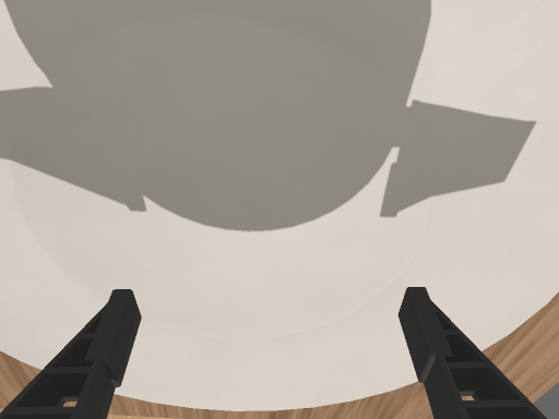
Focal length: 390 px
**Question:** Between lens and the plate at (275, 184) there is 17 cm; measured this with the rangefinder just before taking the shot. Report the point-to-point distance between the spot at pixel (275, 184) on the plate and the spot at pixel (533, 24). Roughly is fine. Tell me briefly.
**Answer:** 10 cm

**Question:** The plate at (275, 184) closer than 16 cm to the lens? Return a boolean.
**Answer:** False

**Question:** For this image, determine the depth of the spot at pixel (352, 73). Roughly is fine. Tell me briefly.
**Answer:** 14 cm.

